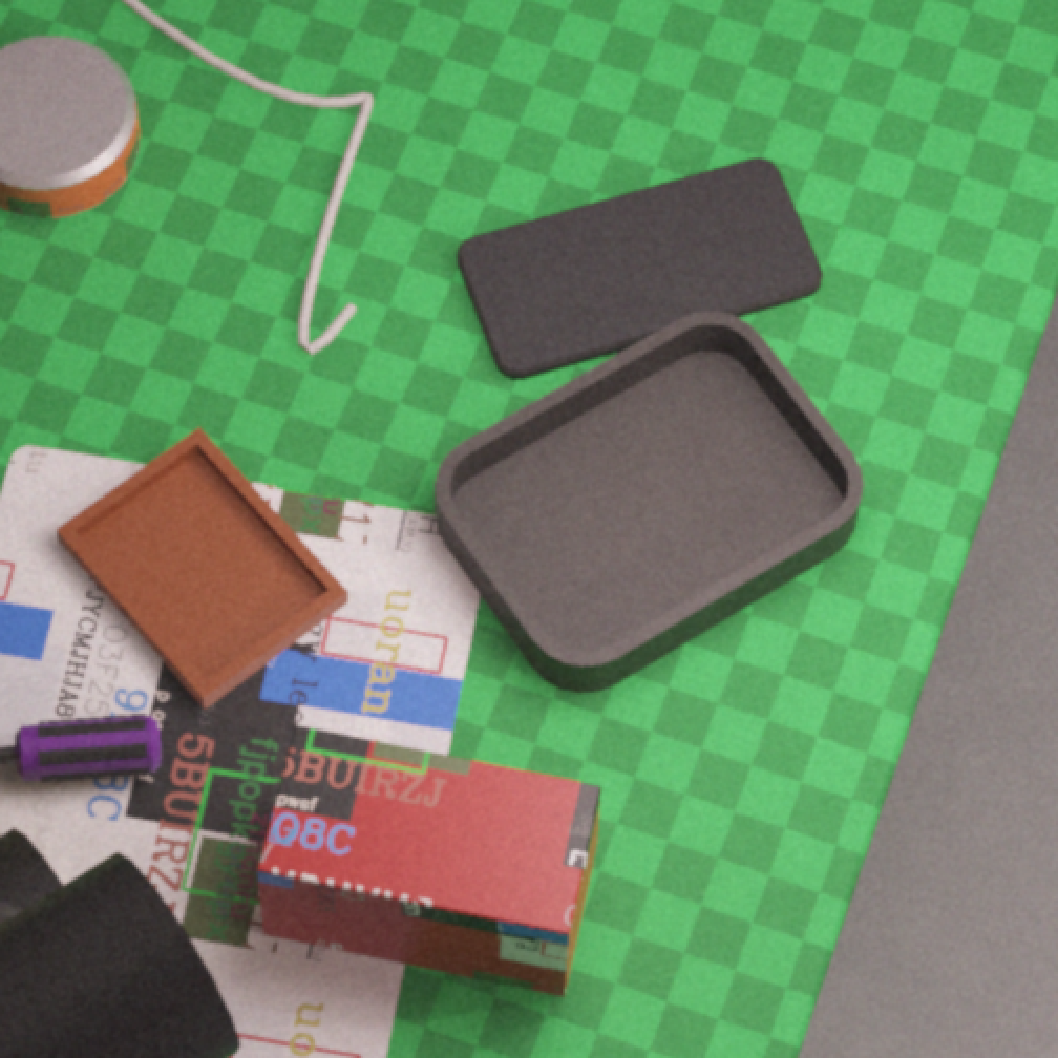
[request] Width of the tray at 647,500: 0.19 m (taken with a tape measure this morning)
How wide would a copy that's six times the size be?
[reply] It works out to 1.14 m.
